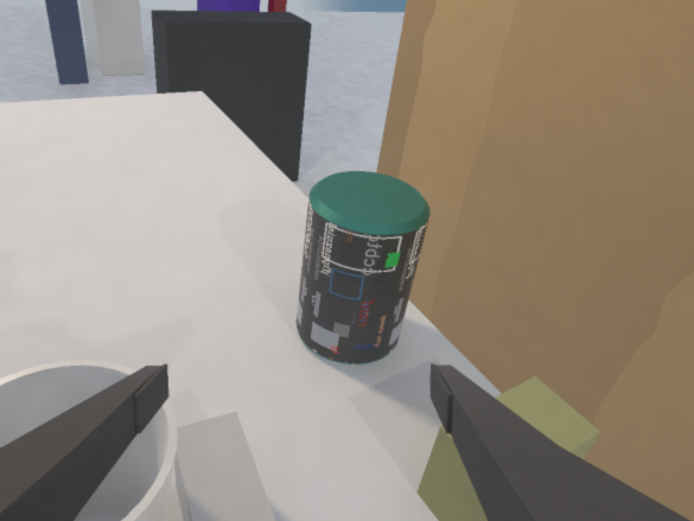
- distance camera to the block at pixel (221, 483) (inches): 8.9
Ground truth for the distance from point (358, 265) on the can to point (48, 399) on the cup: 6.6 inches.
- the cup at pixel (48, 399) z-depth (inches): 8.5
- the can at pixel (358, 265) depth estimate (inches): 12.1
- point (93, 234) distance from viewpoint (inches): 17.4
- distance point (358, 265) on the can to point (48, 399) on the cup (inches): 6.6
